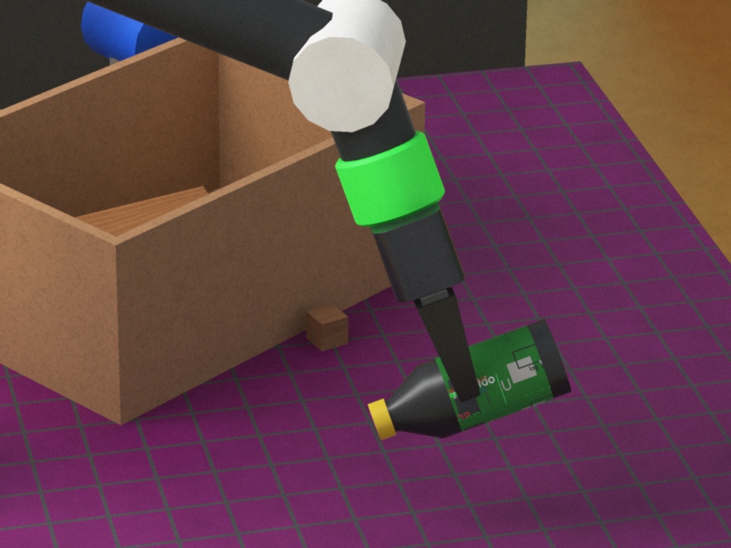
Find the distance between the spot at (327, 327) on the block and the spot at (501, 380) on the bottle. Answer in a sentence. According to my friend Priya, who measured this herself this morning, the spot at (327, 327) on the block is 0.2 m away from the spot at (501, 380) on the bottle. The spot at (327, 327) on the block and the spot at (501, 380) on the bottle are 0.2 m apart.
